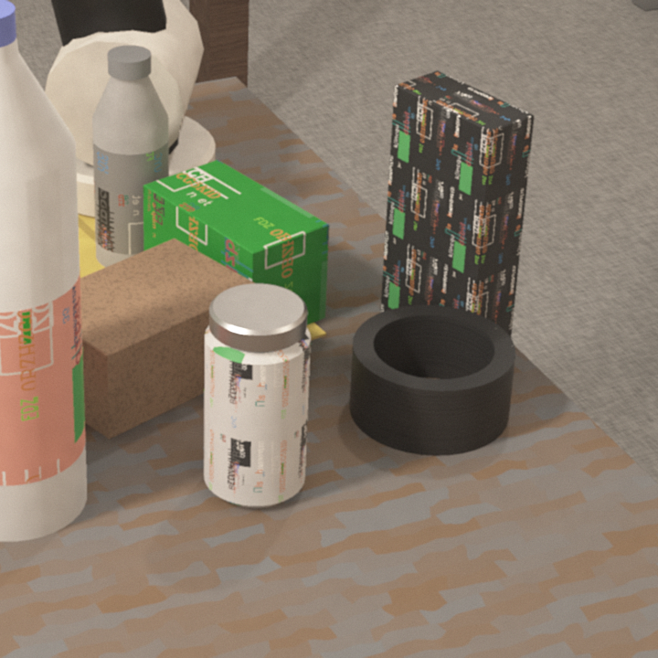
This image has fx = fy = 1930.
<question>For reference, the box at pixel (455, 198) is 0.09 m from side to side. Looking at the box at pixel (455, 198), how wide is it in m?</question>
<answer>0.09</answer>
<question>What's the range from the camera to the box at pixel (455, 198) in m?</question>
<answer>1.17</answer>
